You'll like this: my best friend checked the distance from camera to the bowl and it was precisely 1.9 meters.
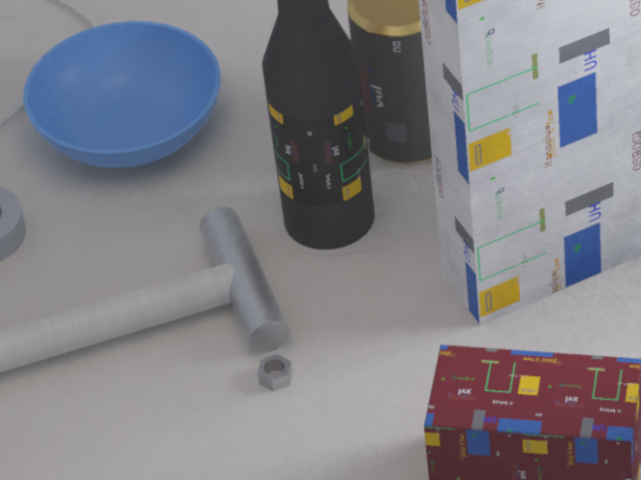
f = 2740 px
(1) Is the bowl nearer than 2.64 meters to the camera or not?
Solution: yes
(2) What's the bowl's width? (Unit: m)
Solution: 0.13
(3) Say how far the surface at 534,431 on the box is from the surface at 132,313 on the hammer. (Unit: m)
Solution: 0.3
